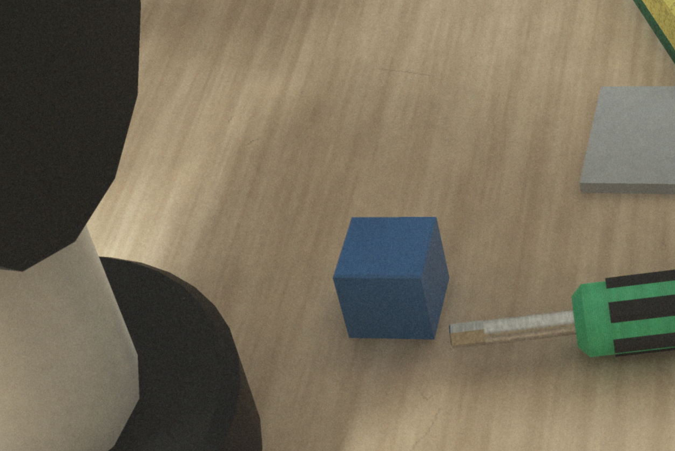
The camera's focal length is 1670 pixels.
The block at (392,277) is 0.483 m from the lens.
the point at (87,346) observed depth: 0.425 m
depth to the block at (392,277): 0.483 m
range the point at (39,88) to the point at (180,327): 0.123 m
